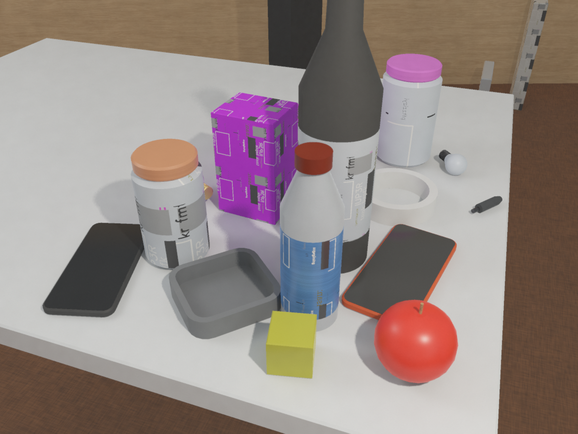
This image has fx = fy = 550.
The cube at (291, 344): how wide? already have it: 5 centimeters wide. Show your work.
Actual size = 5.0 cm (as stated)
Answer: 5.0 cm
